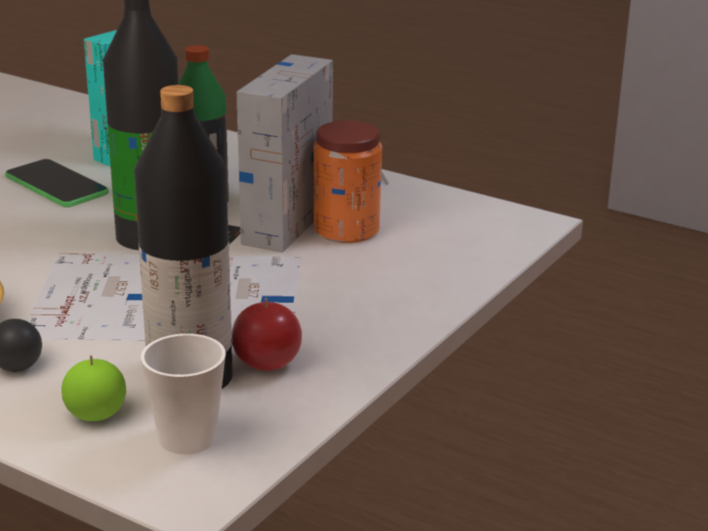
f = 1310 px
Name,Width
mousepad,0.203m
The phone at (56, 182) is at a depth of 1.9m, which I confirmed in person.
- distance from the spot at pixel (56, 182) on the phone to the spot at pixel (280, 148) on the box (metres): 0.416
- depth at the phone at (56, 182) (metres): 1.9
